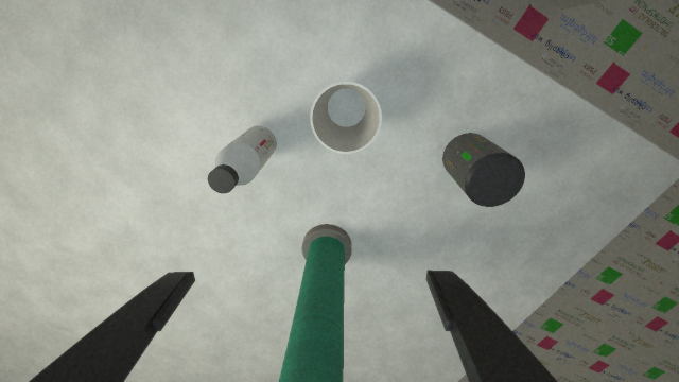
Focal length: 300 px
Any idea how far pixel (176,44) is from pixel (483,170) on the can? 45 cm
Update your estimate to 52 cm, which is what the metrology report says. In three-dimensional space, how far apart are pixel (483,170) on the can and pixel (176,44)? 52 cm
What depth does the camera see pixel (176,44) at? 49 cm
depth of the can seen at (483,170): 43 cm
